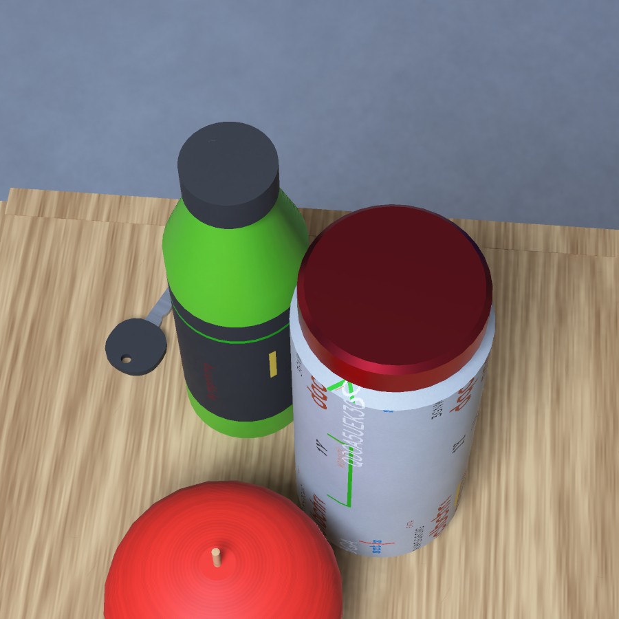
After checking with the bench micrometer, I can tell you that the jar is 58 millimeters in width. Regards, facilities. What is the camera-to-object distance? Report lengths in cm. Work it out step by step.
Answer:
Actual size ≈ 5.8 cm (as stated)
Edges: (291, 381), (484, 381)
Size in pixels = 484 - 291 = 193 px
Focal length ≈ 1570 px
Distance from the camera = focal length · actual size / size in pixels = 1570 · 5.8 / 193 = 47.2 cm
